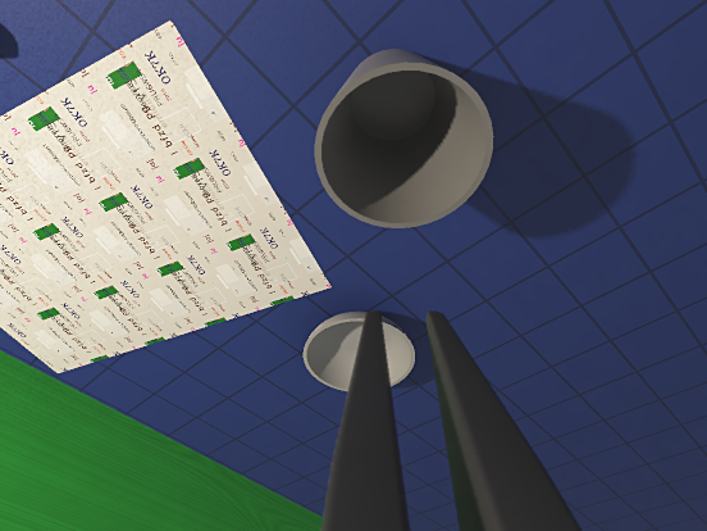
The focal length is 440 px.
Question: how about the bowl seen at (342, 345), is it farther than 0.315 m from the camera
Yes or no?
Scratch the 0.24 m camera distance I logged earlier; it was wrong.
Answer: Yes.

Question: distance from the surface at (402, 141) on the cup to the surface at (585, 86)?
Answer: 0.107 m.

